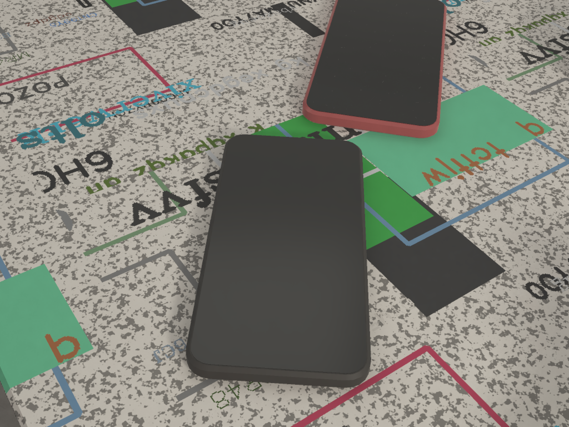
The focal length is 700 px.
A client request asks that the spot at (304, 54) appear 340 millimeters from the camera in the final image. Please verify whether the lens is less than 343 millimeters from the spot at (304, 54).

no

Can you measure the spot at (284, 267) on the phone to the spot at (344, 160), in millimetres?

80 millimeters

